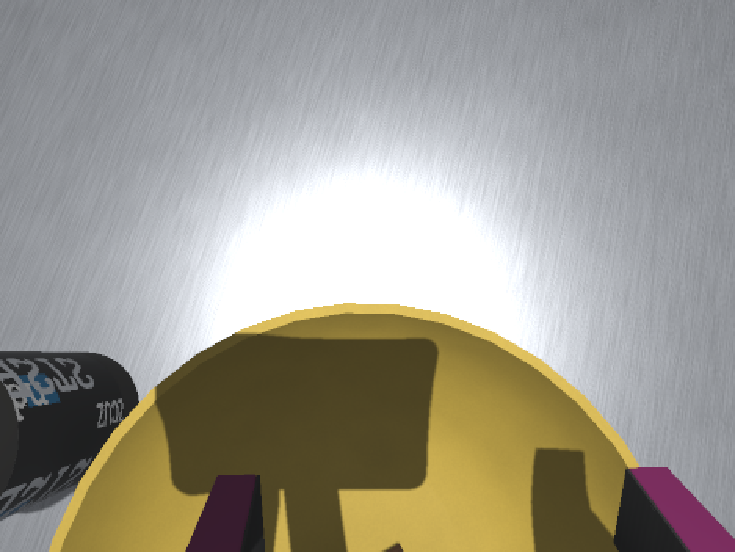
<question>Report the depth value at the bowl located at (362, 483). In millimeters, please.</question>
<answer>195</answer>
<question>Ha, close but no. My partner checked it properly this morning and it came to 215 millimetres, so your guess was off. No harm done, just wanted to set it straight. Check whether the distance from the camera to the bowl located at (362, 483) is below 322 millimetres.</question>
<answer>yes</answer>
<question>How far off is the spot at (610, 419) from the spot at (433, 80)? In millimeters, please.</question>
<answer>173</answer>
